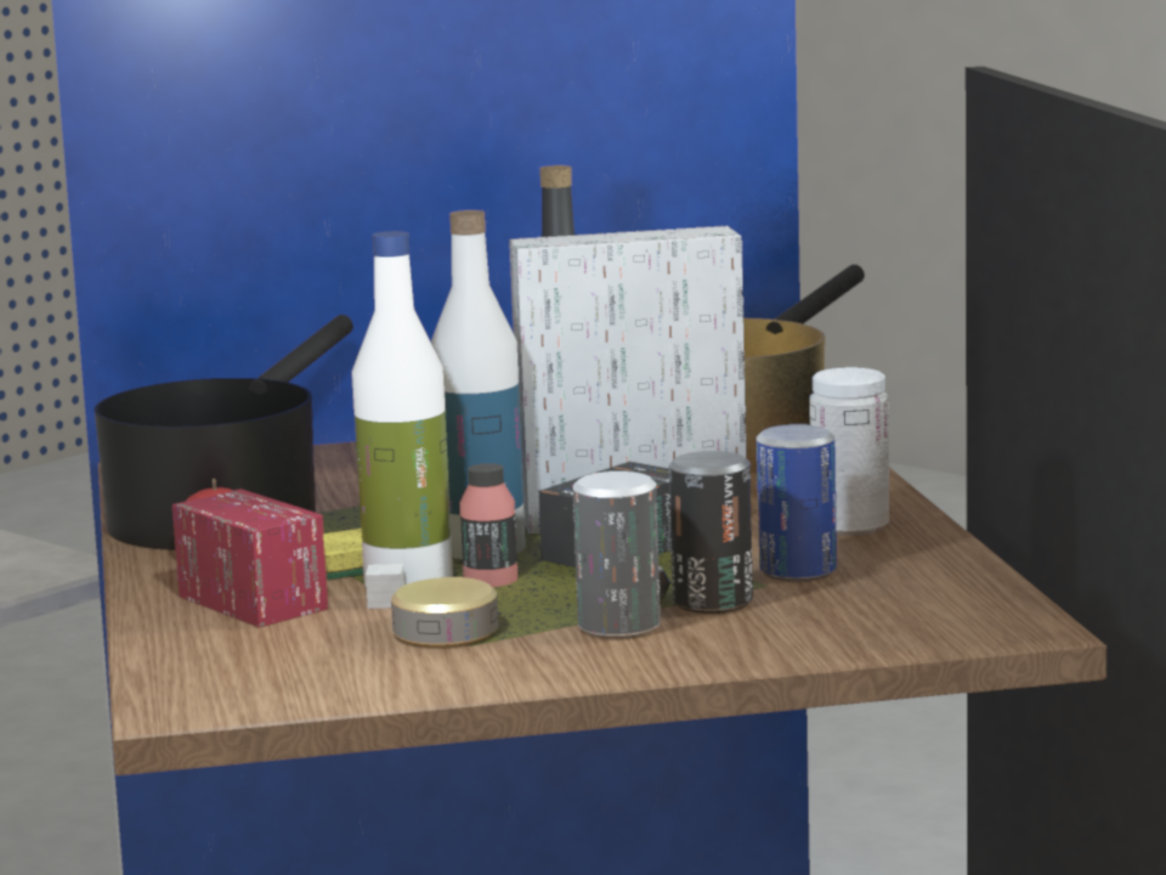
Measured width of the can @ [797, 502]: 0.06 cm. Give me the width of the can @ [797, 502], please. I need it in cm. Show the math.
0.06 cm can't be right, so I'll go by the picture.
Depth ≈ 228.5 cm
Edge pixels: (758, 503), (835, 502)
Size in the image = √((835 − 758)² + (503 − 502)²) = 77 px
Focal length ≈ 2720 px
True size = depth × size in the image ÷ focal length = 228.5 × 77 ÷ 2720 = 6.5 cm
